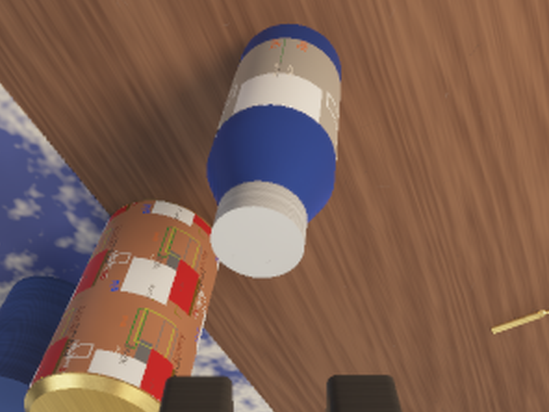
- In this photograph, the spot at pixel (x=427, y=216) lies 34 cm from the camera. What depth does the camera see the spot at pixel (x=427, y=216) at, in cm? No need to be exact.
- 34 cm
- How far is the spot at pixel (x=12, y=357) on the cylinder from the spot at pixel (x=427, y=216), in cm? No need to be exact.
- 23 cm
